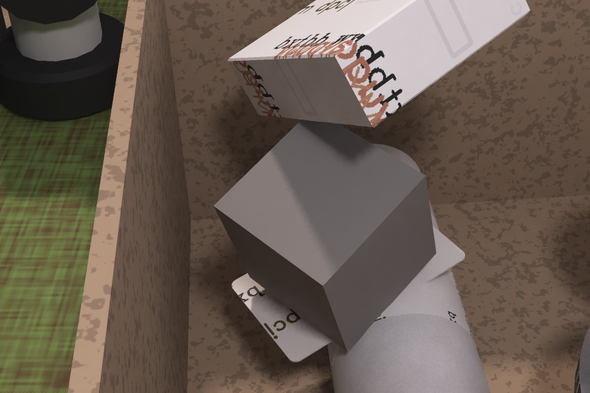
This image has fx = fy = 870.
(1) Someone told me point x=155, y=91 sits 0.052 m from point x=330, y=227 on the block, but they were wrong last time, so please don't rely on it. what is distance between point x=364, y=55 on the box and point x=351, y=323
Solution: Looks like 0.104 m.
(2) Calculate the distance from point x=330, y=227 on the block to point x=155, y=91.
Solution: Estimated: 0.087 m.
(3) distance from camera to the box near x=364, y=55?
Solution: 0.278 m, roughly.
